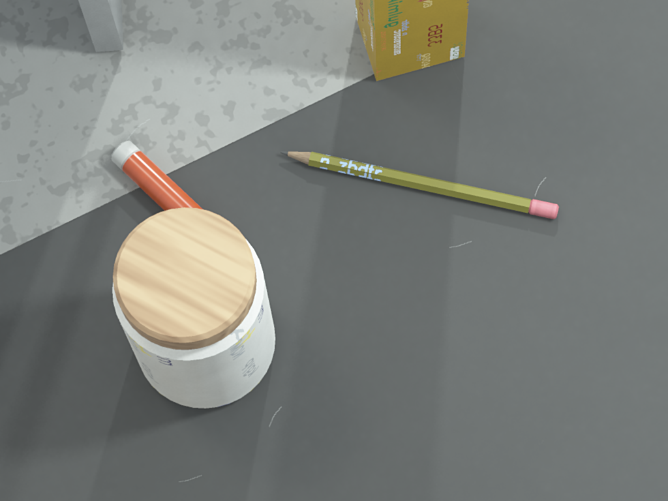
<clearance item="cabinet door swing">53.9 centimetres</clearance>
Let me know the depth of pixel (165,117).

approximately 99.6 centimetres

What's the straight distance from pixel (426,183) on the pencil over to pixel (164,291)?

approximately 17.8 centimetres

